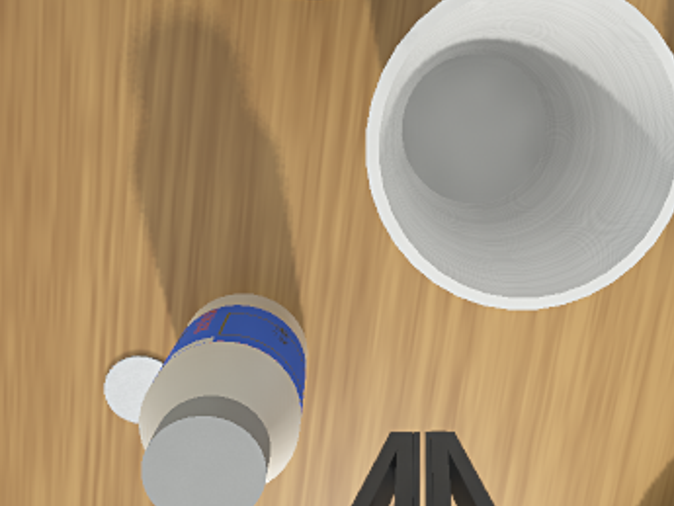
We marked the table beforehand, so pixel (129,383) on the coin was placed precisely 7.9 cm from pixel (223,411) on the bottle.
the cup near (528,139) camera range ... 21.5 cm
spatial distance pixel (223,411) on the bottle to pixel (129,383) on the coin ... 7.9 cm
